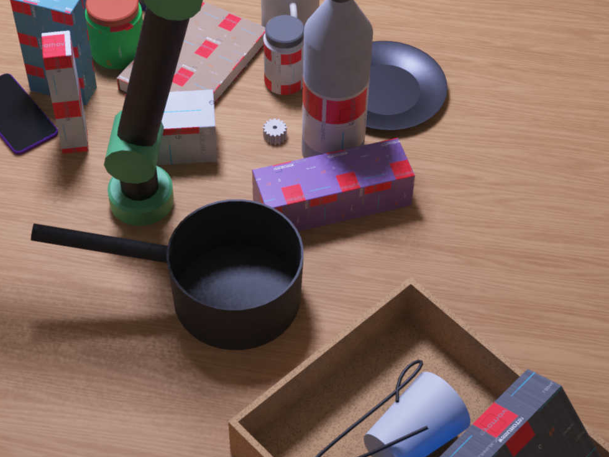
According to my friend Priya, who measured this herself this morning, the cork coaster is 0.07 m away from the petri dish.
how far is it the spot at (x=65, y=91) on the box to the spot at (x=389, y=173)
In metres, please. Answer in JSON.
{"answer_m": 0.44}
